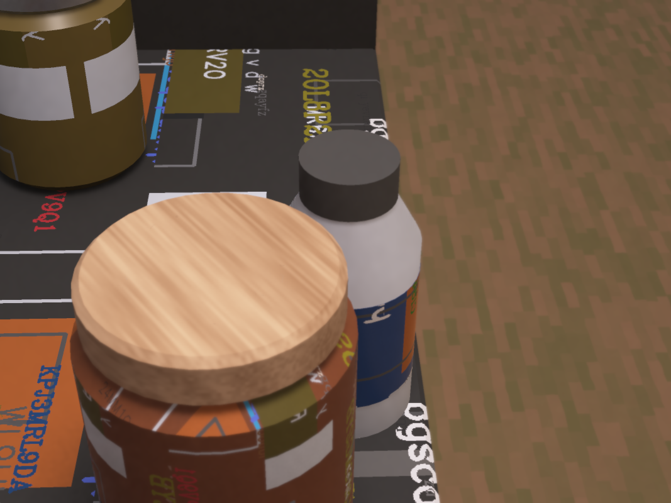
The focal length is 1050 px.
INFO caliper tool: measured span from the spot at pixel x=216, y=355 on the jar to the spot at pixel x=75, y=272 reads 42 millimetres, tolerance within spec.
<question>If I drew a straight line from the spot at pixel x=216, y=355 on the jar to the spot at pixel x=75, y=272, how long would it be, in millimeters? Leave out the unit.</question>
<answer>42</answer>
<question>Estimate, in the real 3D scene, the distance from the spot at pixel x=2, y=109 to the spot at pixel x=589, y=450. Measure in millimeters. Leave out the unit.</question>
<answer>965</answer>
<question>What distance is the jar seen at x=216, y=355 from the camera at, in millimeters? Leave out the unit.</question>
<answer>202</answer>
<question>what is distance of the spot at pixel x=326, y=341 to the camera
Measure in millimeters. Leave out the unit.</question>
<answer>215</answer>
